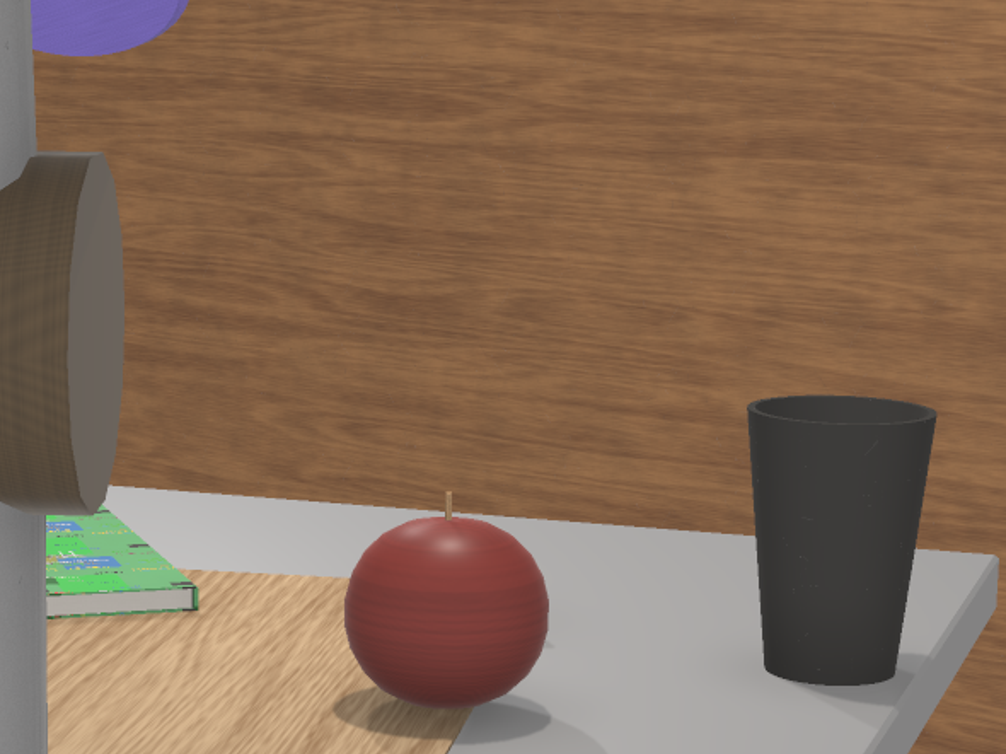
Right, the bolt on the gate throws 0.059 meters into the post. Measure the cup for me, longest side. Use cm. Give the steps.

Distance: about 118.4 cm
Edges: (842, 396), (842, 684)
Size in pixels = 684 - 396 = 288 px
Focal length: about 2950 px
True size = distance * size in pixels / focal length = 118.4 * 288 / 2950 = 11.6 cm
